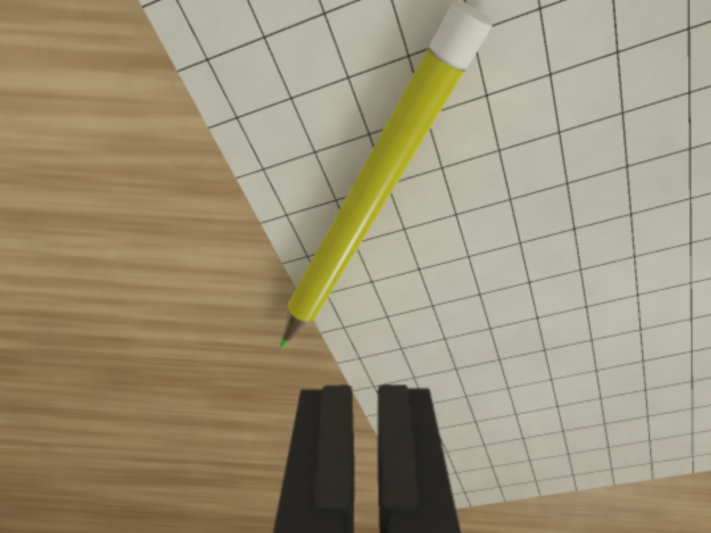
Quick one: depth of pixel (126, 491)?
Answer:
31 cm
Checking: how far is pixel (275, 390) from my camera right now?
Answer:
25.2 cm
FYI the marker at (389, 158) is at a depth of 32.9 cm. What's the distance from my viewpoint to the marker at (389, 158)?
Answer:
32.9 cm
